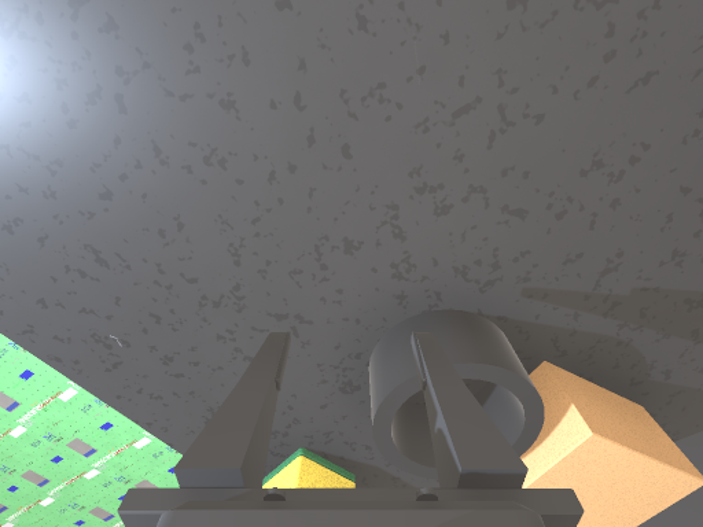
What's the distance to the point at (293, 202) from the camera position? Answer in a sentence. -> The scene depth at the point at (293, 202) is 19.9 cm.
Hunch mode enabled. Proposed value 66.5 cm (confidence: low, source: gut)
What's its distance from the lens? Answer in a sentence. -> Seen from the camera, the point at (293, 202) lies at a depth of 19.9 cm.
